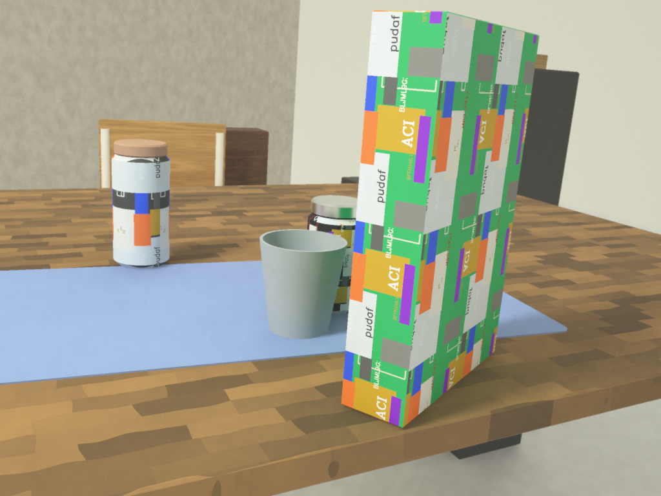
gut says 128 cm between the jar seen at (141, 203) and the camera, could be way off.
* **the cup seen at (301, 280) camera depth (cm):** 61.5
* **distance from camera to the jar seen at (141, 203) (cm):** 79
